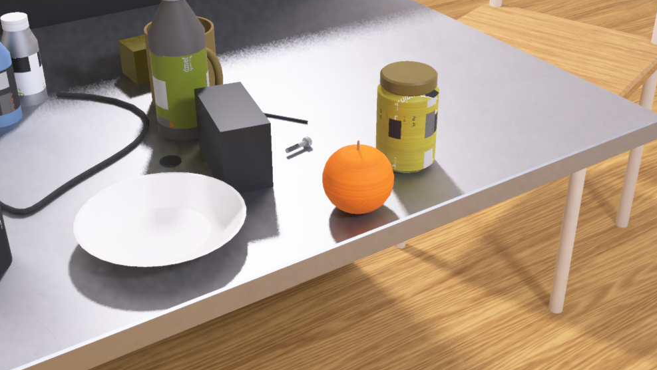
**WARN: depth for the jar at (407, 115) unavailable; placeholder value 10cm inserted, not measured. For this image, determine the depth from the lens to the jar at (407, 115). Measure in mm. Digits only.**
884

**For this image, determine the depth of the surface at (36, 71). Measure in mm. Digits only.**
1056

